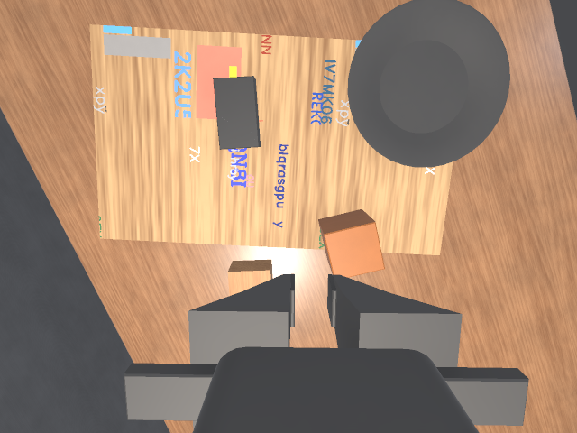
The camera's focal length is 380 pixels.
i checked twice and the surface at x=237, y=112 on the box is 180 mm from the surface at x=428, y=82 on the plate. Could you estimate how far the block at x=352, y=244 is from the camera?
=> 325 mm
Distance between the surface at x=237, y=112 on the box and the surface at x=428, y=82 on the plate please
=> 180 mm
